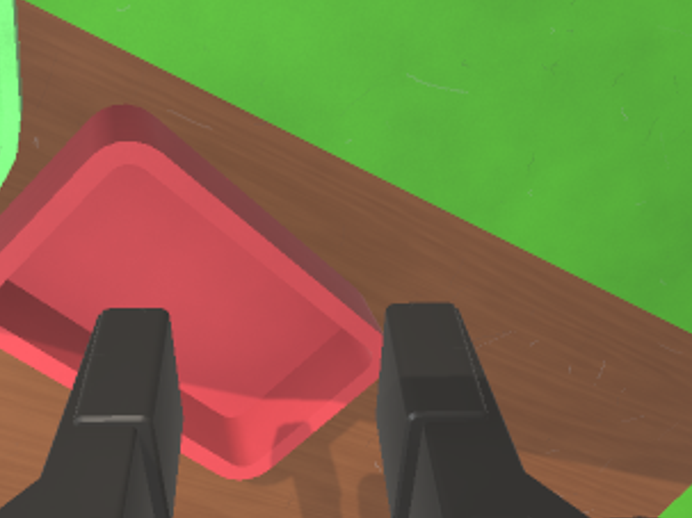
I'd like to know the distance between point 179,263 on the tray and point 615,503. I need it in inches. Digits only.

10.1

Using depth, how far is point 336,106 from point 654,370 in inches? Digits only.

7.6

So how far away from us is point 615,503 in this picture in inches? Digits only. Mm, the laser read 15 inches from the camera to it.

15

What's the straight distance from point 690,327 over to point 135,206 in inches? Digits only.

9.2

